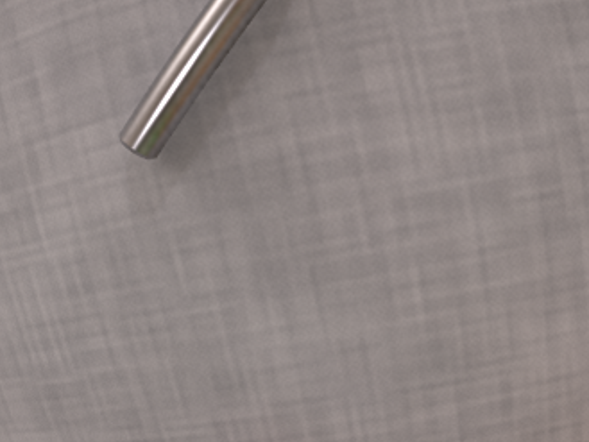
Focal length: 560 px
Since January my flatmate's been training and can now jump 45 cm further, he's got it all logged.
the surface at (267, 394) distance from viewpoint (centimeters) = 13.5
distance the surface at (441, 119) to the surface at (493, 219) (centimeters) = 2.5
